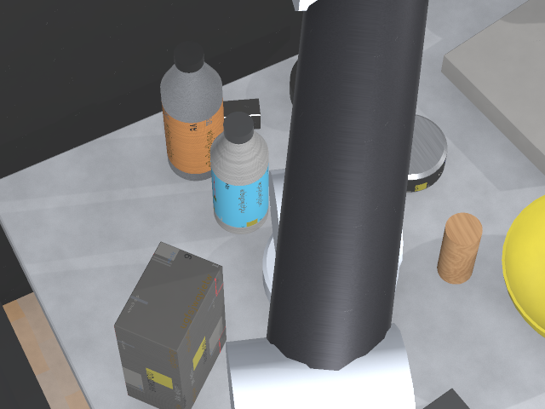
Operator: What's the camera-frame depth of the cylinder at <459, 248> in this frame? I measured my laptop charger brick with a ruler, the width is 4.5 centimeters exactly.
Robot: About 152.3 centimeters
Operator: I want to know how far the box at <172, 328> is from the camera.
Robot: About 138.3 centimeters
